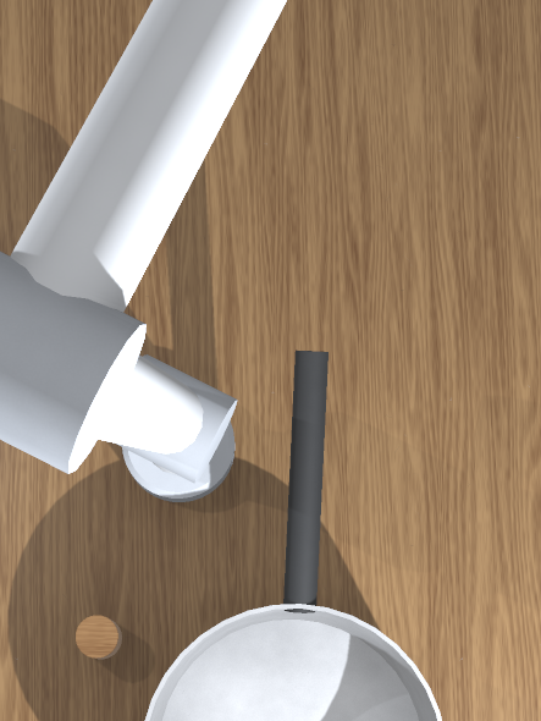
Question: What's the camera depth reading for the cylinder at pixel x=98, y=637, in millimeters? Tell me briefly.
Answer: 1309 millimeters.

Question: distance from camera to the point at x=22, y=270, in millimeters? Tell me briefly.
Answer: Approximately 674 millimeters.

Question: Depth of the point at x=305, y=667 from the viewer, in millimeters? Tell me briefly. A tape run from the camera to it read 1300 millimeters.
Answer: Using the given value, 1300 millimeters.

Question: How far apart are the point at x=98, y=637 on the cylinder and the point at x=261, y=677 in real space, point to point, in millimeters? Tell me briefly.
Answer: Straight line: 118 millimeters.

